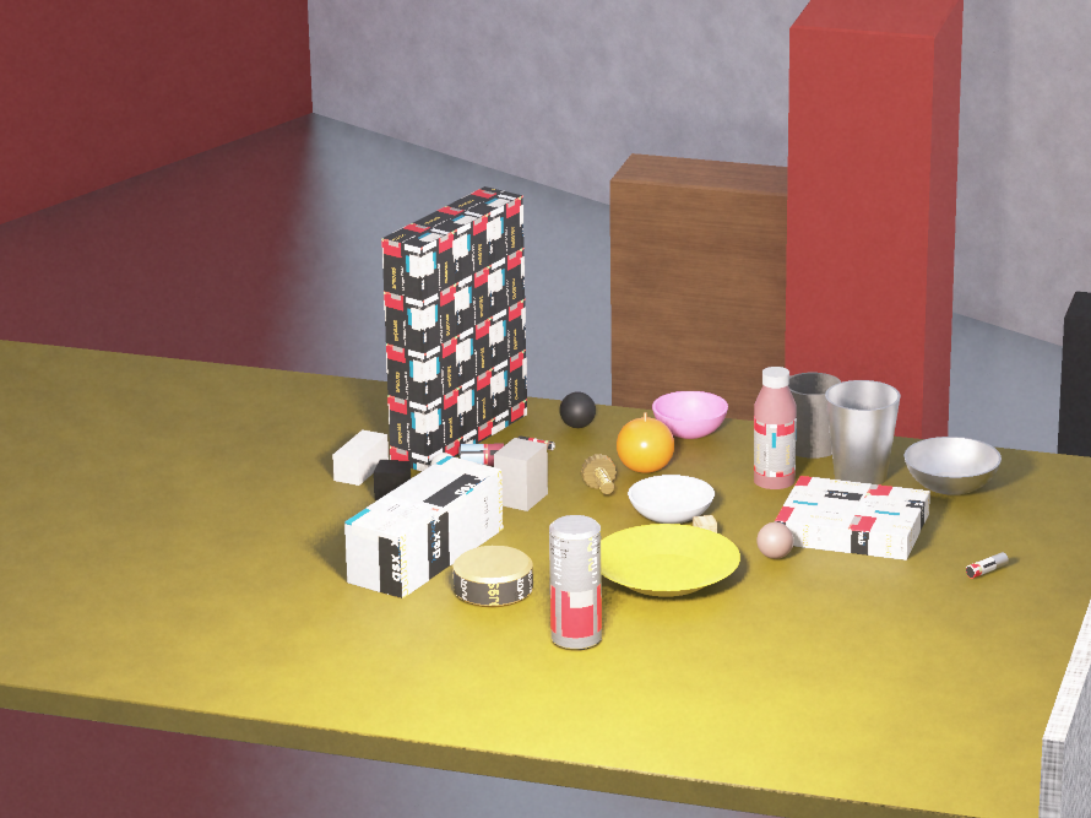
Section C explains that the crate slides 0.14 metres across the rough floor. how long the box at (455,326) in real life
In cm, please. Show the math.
Distance from the camera: about 405.0 cm
Edge pixels: (452, 203), (457, 455)
Apparent size = sqrt((457 - 452)^2 + (455 - 203)^2) = 252 px
Focal length: about 3530 px
True size = distance from the camera * apparent size / focal length = 405.0 * 252 / 3530 = 28.9 cm
